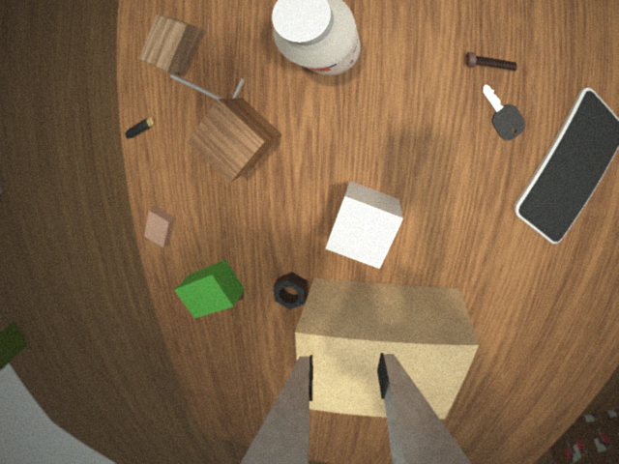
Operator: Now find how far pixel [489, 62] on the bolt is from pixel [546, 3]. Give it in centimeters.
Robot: 9.3 cm.
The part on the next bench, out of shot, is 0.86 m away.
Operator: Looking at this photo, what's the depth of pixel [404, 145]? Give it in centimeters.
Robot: 24.9 cm.
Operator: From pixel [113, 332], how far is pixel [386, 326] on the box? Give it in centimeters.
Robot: 175.4 cm.
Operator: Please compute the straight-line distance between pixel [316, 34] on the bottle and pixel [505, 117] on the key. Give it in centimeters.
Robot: 17.9 cm.
